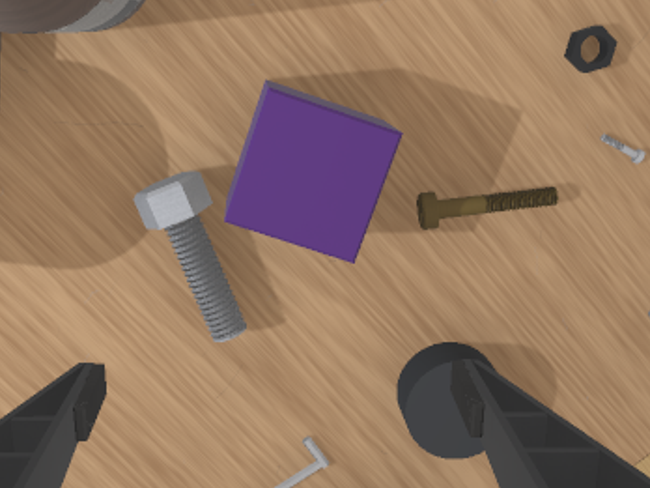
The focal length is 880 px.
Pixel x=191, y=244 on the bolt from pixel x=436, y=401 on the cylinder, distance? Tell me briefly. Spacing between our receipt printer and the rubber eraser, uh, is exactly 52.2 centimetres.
About 12.1 centimetres.
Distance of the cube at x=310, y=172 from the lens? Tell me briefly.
Close to 31.2 centimetres.
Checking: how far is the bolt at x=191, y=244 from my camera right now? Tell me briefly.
Maybe 34.5 centimetres.
